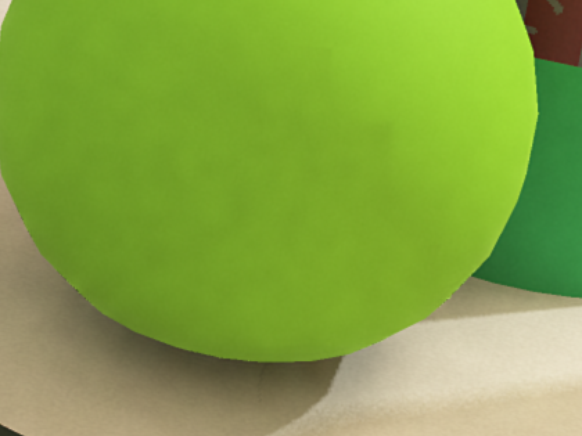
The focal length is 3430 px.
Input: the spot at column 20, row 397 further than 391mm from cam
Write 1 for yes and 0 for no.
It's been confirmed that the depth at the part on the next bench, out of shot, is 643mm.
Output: 1
